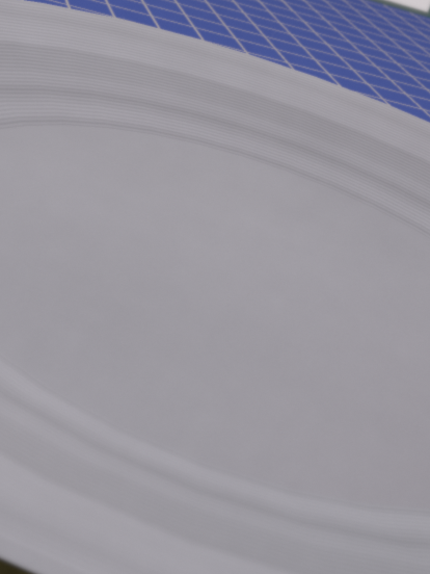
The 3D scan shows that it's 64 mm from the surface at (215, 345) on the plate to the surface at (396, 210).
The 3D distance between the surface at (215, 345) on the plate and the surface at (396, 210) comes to 64 mm.
